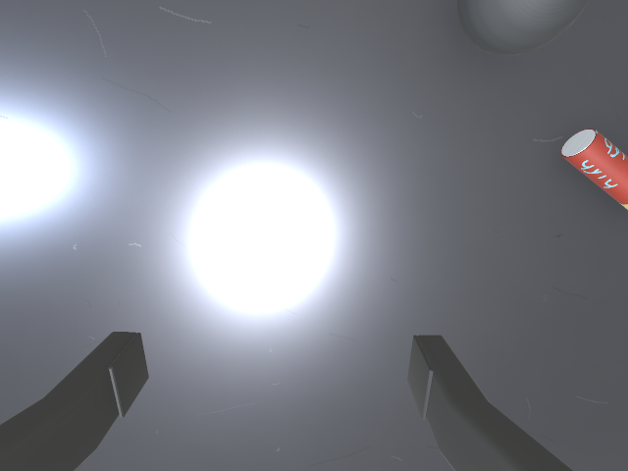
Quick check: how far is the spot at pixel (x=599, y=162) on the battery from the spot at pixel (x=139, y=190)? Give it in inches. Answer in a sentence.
It comes to 7.7 in.
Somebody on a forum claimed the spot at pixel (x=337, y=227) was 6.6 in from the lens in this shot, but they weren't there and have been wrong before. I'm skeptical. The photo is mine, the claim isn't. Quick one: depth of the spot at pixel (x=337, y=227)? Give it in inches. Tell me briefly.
Close to 6.2 in.
